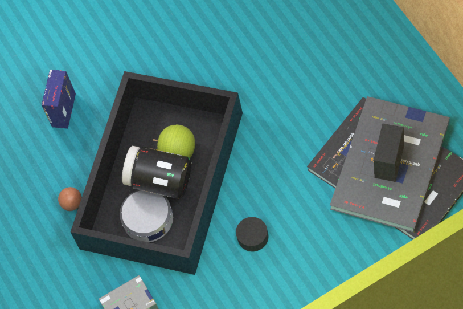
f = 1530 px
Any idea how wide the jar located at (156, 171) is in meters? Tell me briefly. roughly 0.07 m
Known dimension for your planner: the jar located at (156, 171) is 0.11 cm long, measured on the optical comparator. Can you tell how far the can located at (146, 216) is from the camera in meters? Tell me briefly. That's 2.5 m.
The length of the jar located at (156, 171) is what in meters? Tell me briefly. Roughly 0.11 m. The 0.11 cm figure must have the wrong number or unit.
